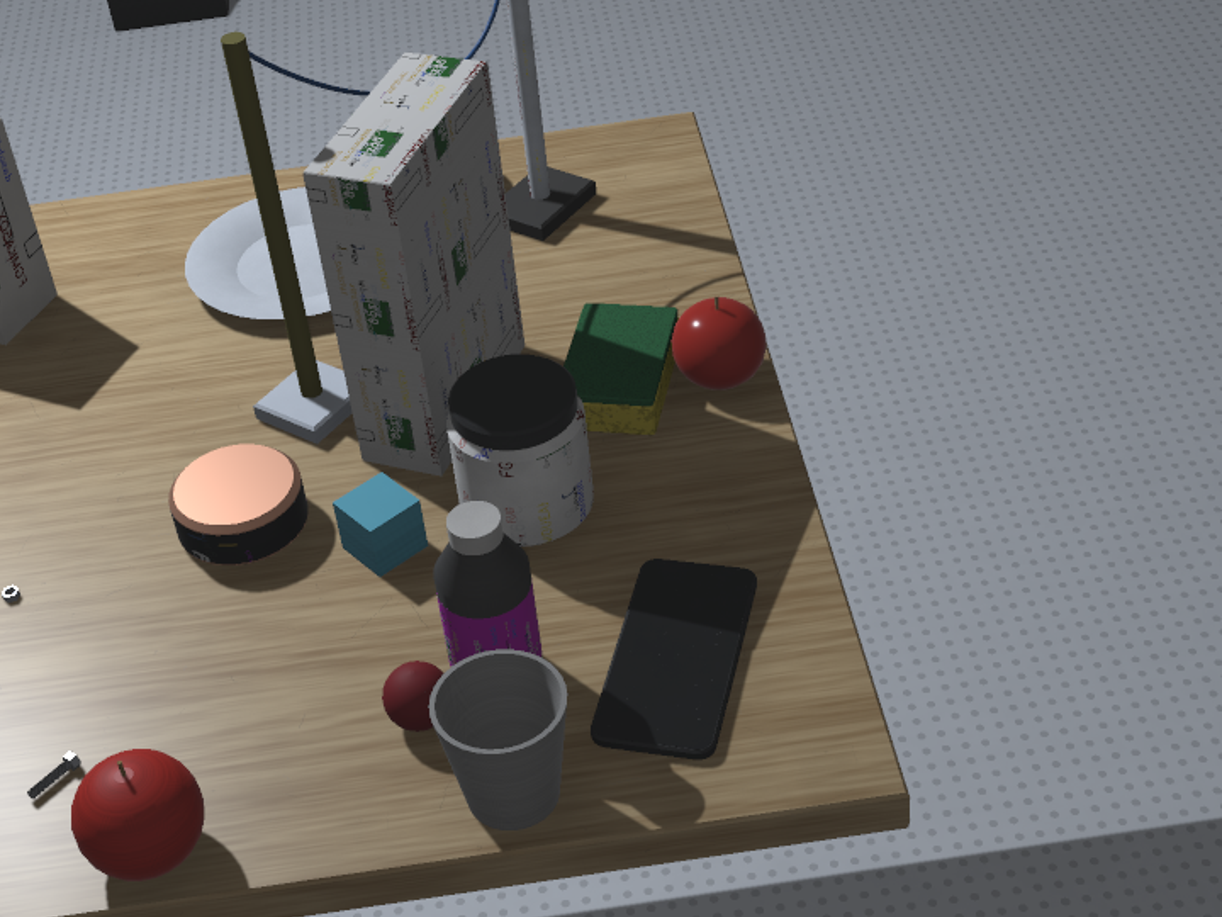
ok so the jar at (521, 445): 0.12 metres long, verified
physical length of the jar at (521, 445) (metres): 0.12
